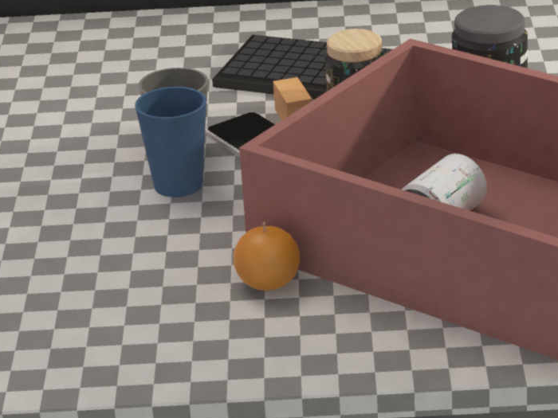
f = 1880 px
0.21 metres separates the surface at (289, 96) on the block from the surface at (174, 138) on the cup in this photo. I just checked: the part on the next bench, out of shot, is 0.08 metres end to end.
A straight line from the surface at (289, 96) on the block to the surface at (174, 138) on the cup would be 0.21 metres long.
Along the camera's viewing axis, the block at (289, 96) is 2.16 metres out.
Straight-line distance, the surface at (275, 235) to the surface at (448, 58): 0.33 metres.
